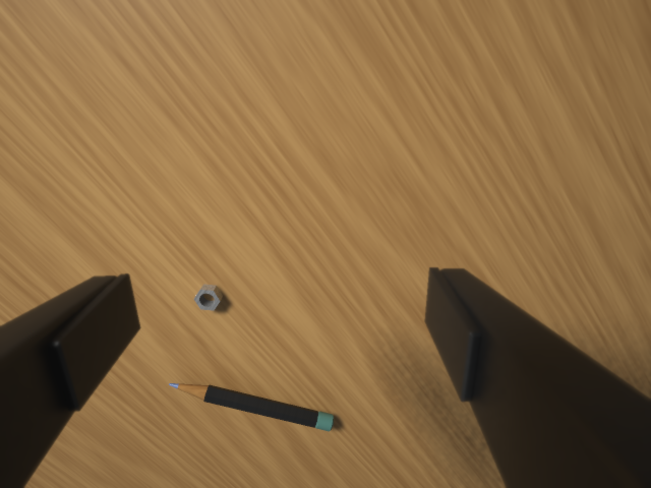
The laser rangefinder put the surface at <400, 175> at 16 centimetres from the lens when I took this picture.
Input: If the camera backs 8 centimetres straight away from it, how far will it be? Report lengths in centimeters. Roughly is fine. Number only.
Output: 24
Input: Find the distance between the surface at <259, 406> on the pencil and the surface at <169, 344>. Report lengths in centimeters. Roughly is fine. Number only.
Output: 5
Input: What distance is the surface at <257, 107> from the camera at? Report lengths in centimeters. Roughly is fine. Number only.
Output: 15
